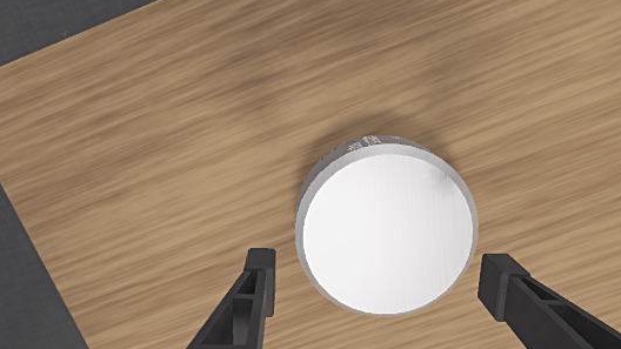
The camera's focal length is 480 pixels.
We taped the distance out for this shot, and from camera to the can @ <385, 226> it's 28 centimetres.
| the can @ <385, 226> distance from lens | 28 centimetres |
